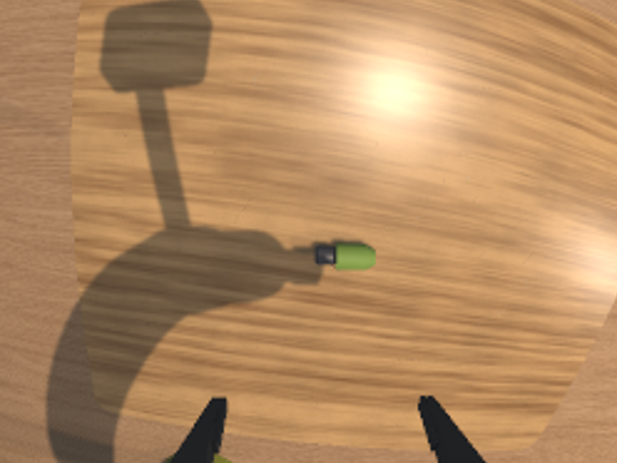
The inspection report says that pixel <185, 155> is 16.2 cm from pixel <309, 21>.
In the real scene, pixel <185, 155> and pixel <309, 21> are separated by 16.2 cm, point to point.
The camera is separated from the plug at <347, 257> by 38.9 cm.
